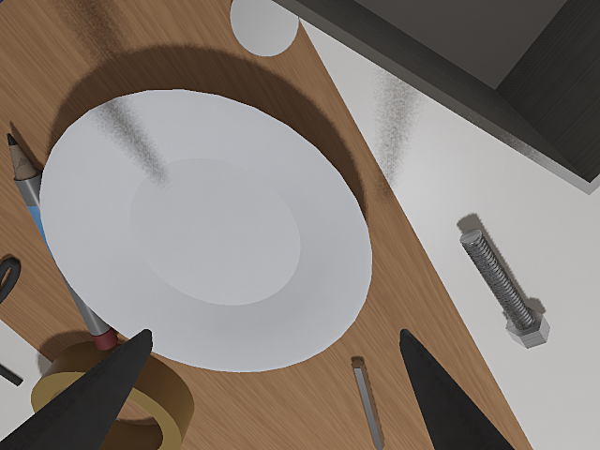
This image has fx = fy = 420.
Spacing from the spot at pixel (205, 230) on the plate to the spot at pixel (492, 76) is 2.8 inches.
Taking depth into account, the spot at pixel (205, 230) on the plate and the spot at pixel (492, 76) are 2.8 inches apart.
